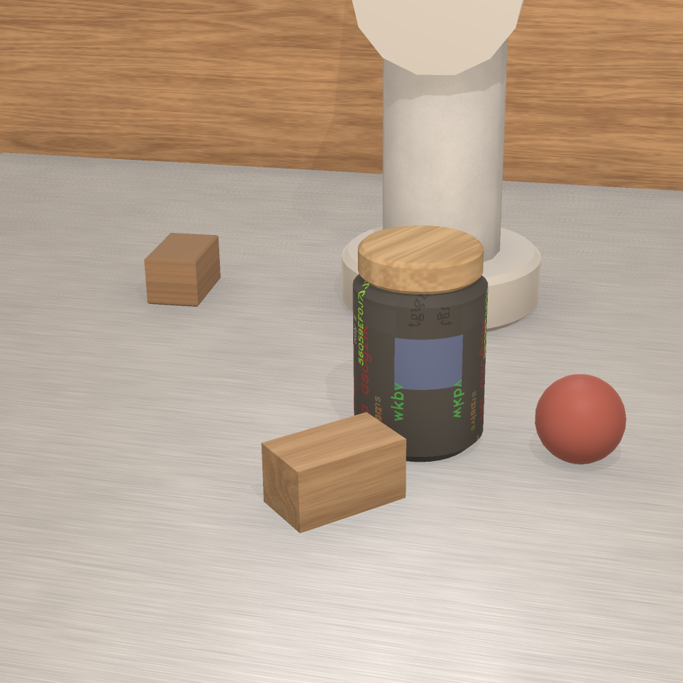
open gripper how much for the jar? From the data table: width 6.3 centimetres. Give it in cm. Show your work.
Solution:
True size = 6.3 cm (from the question)
There's nothing to calculate: the width is 6.3 cm.
